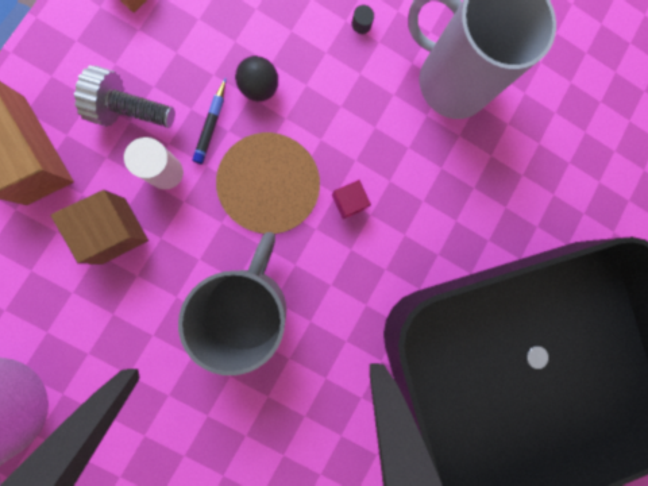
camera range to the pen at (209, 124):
386mm
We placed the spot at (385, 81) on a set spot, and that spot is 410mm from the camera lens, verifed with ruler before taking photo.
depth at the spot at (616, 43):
432mm
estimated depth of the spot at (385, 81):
410mm
